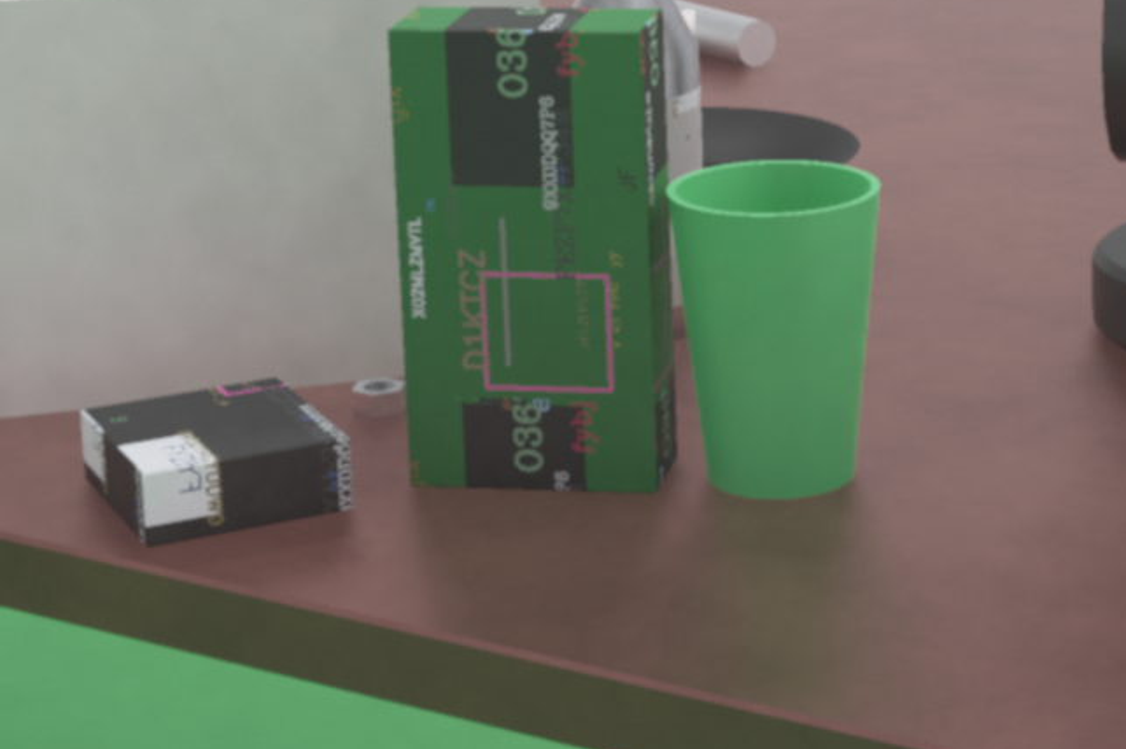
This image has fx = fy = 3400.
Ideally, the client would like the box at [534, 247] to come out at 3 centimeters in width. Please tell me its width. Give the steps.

Depth: about 125.7 cm
Endpoints: (400, 254), (669, 245)
Apparent span = sqrt((669 - 400)^2 + (254 - 245)^2) = 269 px
True span = depth * apparent span / focal length = 125.7 * 269 / 3400 = 9.9 cm
